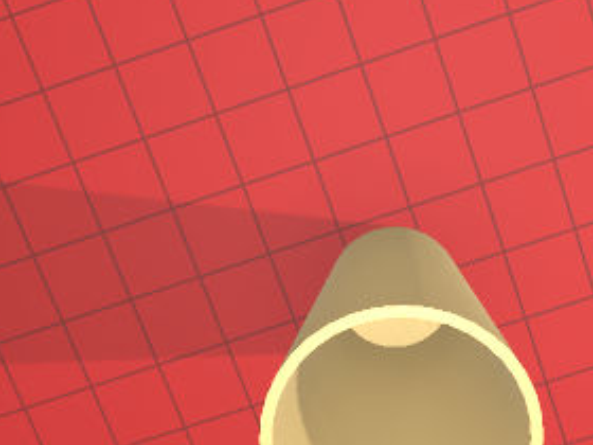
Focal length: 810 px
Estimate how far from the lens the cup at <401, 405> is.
Depth: 27 centimetres.

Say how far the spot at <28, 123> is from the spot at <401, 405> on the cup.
Just about 17 centimetres.

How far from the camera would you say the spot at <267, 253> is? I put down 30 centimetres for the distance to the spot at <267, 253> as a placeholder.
Maybe 31 centimetres.

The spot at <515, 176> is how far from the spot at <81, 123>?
It's about 16 centimetres.

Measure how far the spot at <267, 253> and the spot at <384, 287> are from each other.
10 centimetres

